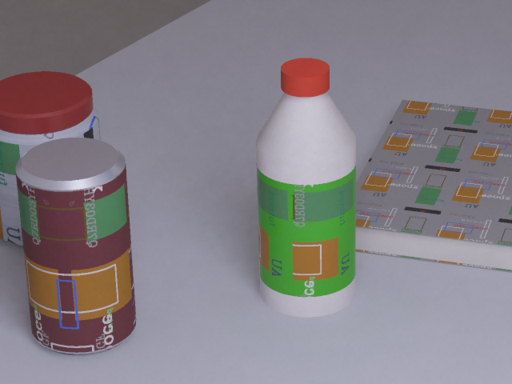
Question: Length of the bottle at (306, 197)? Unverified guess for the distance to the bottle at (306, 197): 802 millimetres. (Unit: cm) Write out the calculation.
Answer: Distance ≈ 107.8 cm
Opposite edges: (306, 58), (306, 316)
Size in pixels = 316 - 58 = 258 px
Focal length ≈ 1720 px
Physical size = distance * size in pixels / focal length = 107.8 * 258 / 1720 = 16.2 cm
